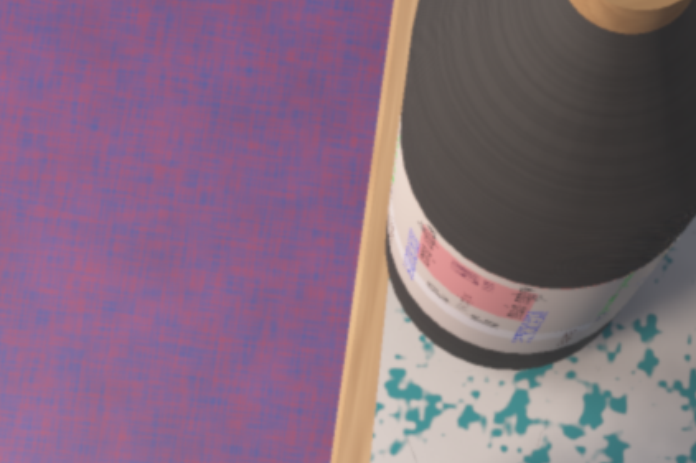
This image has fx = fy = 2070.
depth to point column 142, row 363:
1.341 m
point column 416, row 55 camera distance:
0.496 m
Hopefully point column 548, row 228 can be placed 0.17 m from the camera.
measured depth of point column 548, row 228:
0.494 m
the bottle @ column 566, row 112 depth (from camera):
0.461 m
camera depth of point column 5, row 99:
1.377 m
